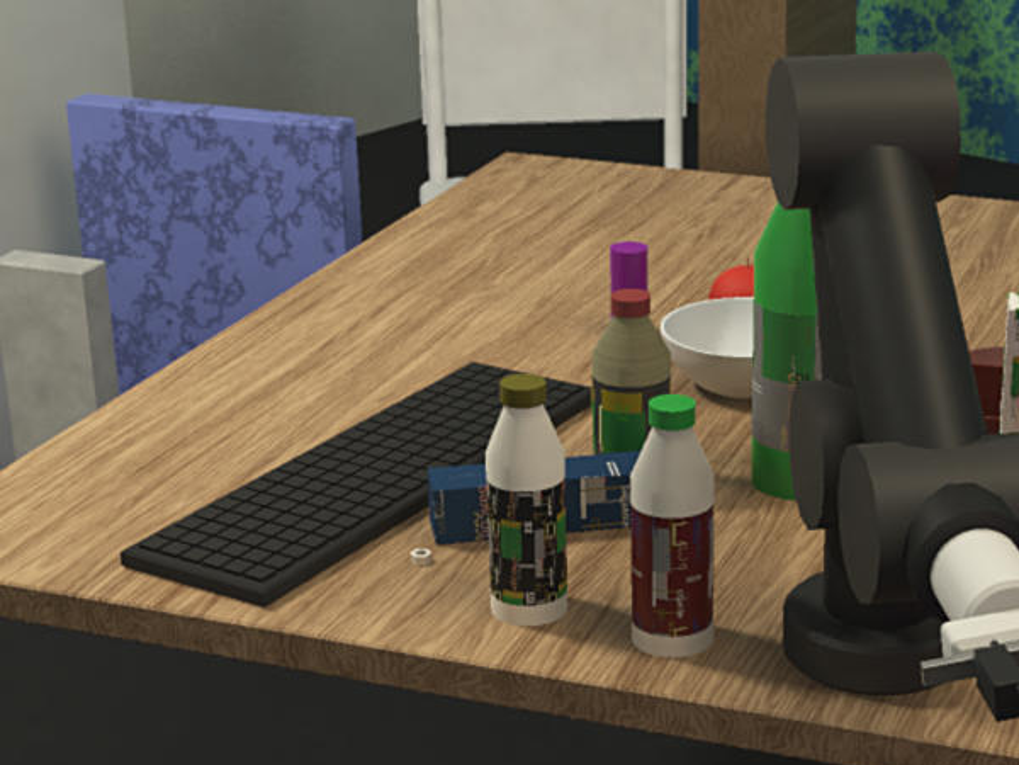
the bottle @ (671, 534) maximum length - 0.17 meters.
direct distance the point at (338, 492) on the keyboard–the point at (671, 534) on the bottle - 0.34 meters.
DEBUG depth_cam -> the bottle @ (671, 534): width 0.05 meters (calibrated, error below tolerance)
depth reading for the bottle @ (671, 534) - 1.28 meters.
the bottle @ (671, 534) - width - 0.05 meters.
